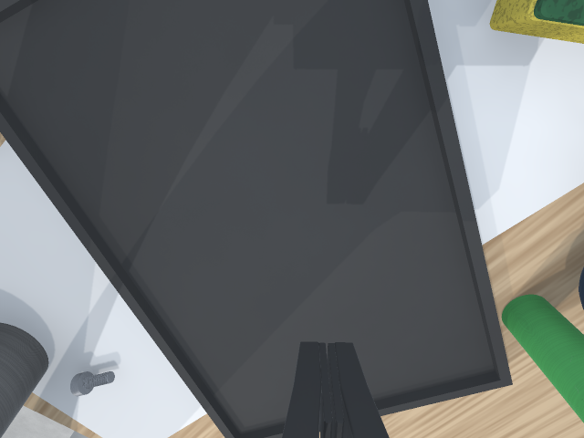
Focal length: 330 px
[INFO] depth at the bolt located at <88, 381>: 23.4 cm.
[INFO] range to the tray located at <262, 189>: 18 cm.
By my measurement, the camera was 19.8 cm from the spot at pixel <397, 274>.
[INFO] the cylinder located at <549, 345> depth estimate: 17.5 cm.
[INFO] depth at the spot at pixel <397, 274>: 19.8 cm.
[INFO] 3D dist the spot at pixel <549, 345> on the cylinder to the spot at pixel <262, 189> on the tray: 17.3 cm.
